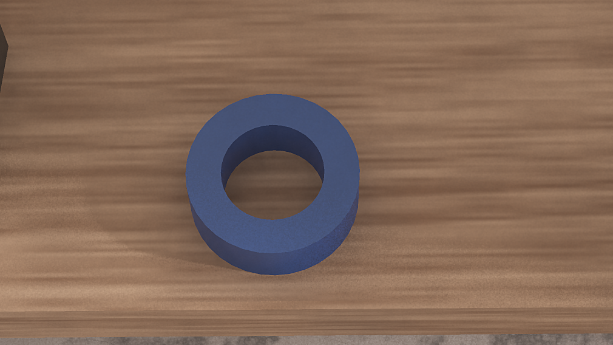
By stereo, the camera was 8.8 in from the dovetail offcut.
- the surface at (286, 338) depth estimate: 46.8 in
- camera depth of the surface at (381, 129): 20.8 in
